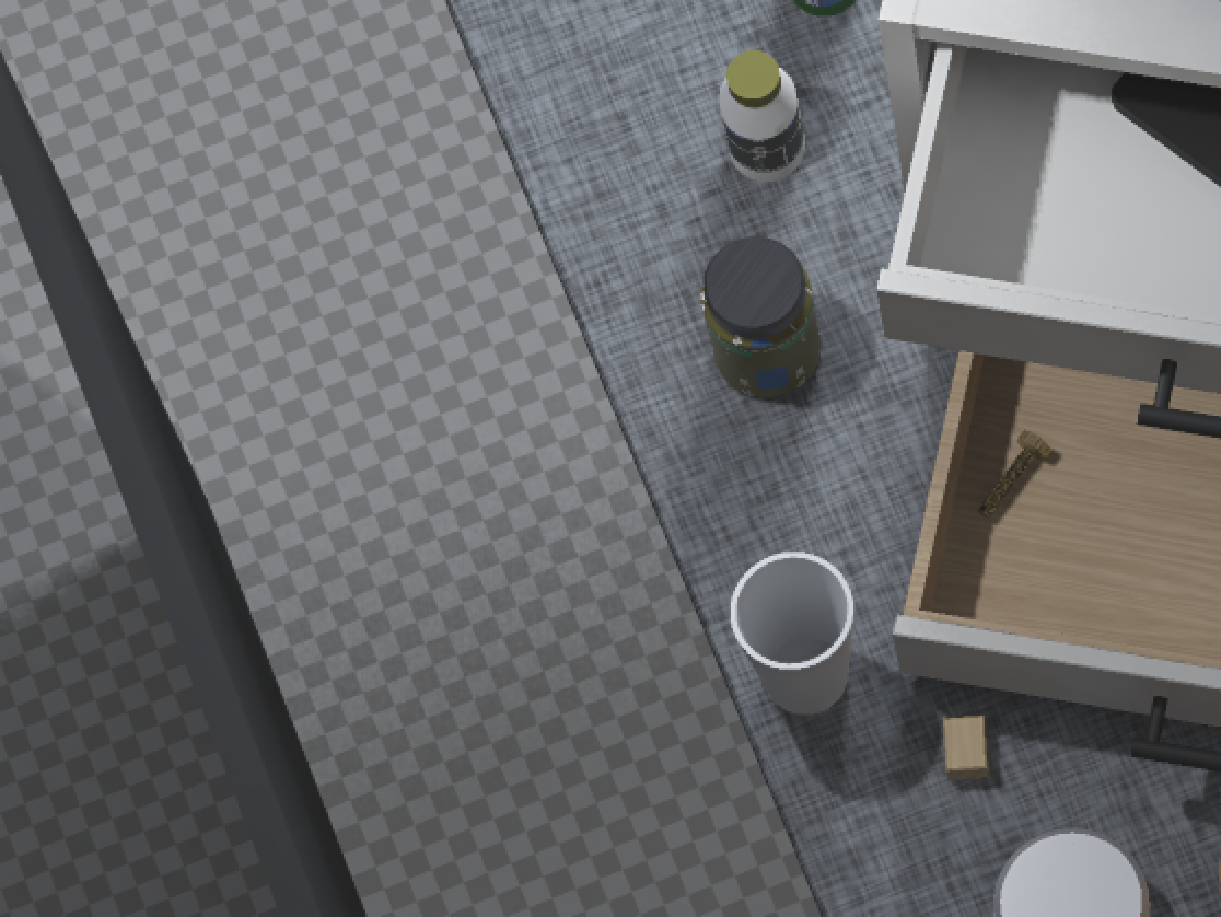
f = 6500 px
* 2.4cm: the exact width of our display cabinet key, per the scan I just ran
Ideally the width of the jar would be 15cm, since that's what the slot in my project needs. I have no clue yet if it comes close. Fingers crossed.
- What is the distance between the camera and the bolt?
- 364cm
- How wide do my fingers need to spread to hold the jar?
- 6cm
